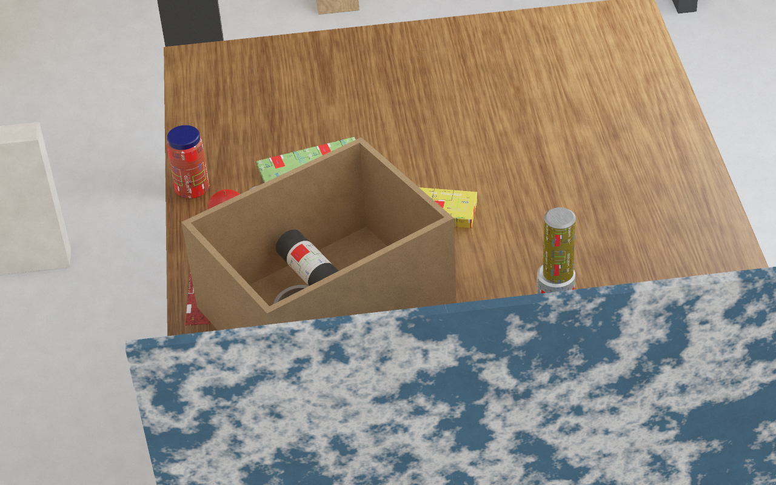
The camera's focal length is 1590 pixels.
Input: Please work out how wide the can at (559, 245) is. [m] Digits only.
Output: 0.05
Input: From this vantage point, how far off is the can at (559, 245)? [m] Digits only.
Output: 2.66
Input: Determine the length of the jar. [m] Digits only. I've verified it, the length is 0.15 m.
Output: 0.15
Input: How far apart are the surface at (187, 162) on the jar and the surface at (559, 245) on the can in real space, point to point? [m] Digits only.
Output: 0.88
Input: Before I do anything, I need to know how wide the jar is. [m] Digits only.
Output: 0.07
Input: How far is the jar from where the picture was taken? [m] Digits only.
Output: 3.13
